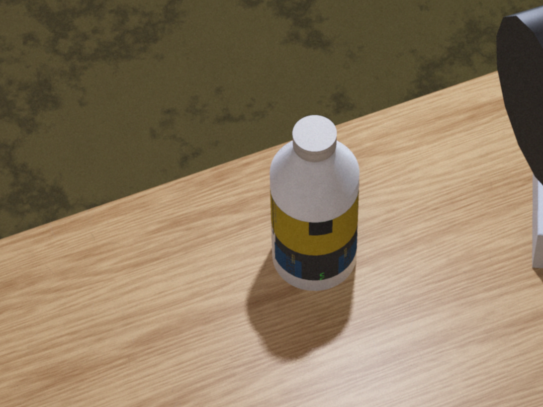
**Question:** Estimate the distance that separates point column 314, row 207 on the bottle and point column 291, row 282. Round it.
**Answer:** around 11 centimeters

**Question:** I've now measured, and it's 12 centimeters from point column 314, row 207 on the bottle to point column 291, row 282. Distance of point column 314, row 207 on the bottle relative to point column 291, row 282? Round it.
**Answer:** 12 centimeters

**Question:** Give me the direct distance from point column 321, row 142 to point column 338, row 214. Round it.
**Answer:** around 7 centimeters

